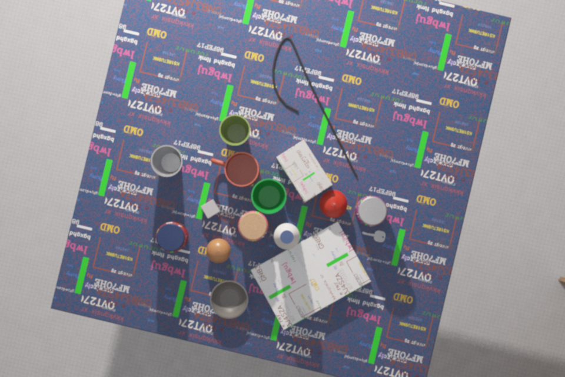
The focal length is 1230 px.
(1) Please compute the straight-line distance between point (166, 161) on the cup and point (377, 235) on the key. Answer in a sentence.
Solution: My estimate is 0.52m.
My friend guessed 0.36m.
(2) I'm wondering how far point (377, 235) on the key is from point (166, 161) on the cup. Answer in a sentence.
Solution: It comes to 0.52m.
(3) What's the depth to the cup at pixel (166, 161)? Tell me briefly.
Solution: Somewhere near 2.88m.
